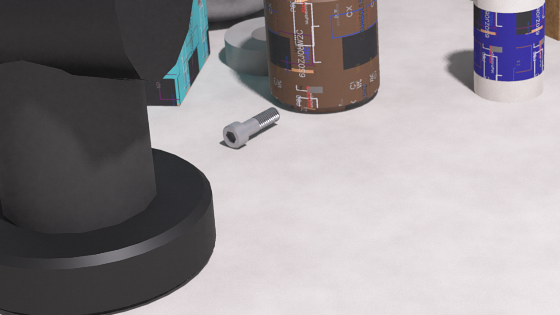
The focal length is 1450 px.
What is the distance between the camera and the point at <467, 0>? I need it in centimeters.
113.3 centimeters
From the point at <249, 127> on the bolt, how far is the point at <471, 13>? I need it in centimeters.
26.8 centimeters
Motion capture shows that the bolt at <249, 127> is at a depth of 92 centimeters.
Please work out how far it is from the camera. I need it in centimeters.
92 centimeters
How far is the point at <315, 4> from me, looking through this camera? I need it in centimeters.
92.2 centimeters
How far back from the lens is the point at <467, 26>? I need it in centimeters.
108.8 centimeters
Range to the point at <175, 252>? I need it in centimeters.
75.3 centimeters
